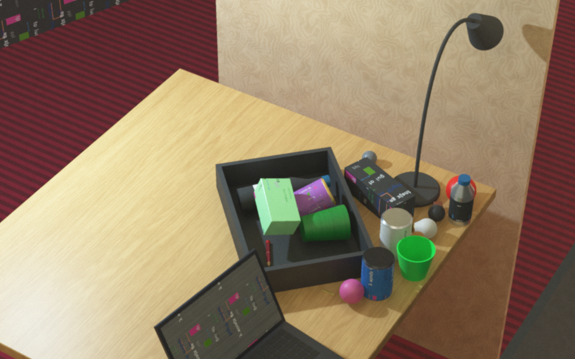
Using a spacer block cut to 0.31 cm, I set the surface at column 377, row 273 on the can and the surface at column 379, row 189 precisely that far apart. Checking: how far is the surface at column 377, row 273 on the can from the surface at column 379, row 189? That 0.31 cm doesn't fit this picture. I'd estimate 0.31 metres.
